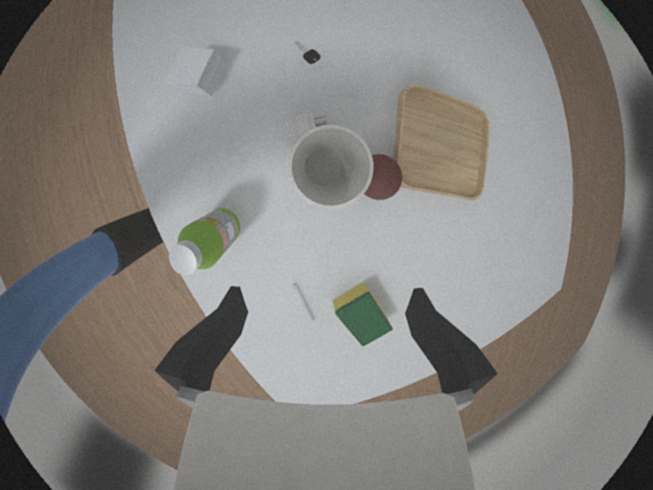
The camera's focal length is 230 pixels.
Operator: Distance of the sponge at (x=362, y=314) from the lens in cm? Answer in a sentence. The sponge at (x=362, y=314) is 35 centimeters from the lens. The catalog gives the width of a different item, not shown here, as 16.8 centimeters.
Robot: That's 35 centimeters.
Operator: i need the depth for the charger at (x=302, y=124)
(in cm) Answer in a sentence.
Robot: The camera is 25.5 centimeters from the charger at (x=302, y=124).
